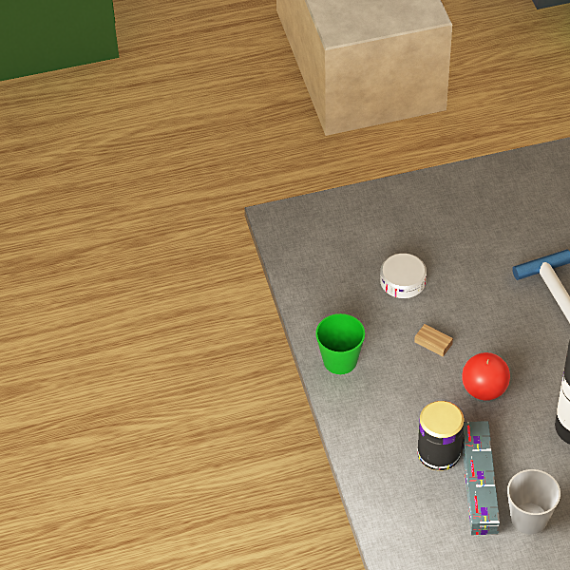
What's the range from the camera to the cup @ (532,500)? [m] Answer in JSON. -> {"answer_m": 3}
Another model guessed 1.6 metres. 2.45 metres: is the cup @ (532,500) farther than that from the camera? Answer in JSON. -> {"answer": true}
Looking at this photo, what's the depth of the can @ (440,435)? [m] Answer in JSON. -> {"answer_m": 2.96}
